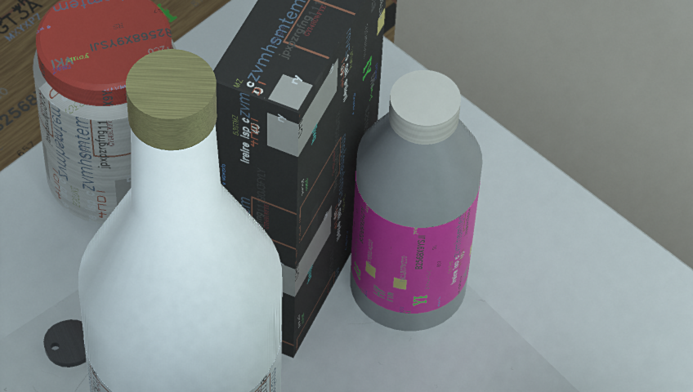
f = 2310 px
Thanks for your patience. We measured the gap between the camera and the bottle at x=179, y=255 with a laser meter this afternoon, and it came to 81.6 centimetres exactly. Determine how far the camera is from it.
81.6 centimetres
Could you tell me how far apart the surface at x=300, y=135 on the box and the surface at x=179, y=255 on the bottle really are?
About 12.7 centimetres
